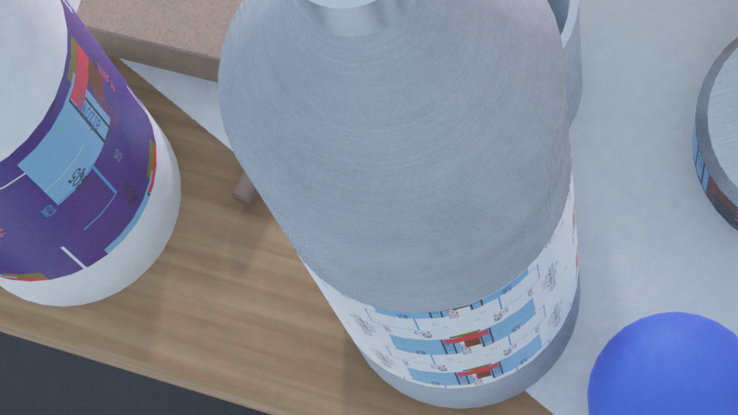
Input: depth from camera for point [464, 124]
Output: approx. 42.6 cm
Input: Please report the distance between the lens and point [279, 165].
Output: approx. 44.2 cm
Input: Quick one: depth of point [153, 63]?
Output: approx. 71.6 cm
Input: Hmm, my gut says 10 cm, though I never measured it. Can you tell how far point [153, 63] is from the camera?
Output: approx. 71.6 cm
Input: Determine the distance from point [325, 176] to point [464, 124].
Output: approx. 3.6 cm
